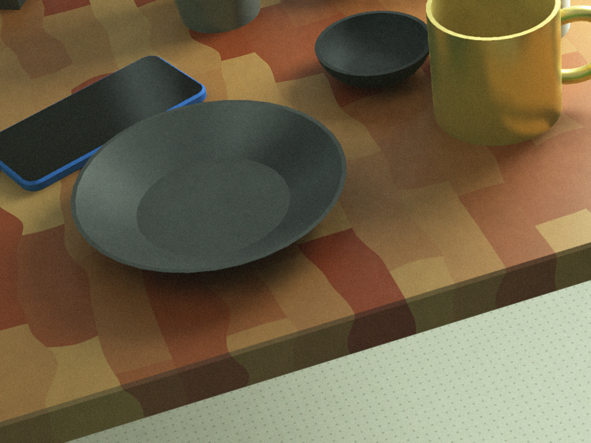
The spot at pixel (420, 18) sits 1.1 m from the camera.
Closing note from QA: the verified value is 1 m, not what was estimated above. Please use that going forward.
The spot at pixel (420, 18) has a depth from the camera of 1 m.
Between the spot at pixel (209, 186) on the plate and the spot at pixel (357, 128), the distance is 0.1 m.
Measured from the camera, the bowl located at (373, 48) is 0.97 m away.
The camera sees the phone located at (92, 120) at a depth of 0.94 m.
